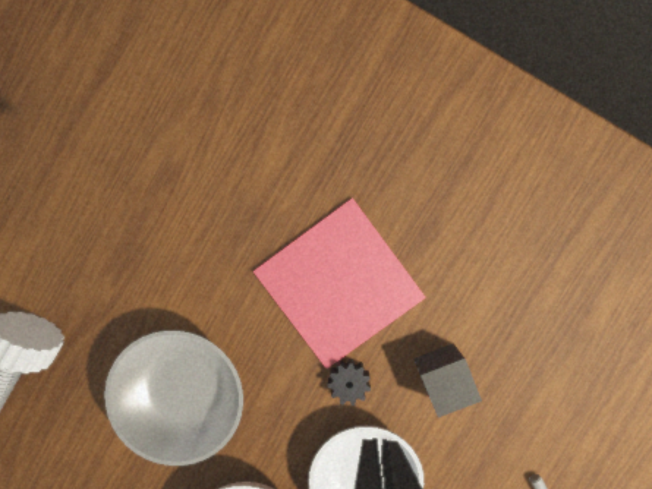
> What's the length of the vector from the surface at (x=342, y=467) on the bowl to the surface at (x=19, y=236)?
30.7 cm.
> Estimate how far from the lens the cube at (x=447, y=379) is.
32.2 cm.
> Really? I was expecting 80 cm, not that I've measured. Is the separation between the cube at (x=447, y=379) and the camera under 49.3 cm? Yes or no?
Yes.
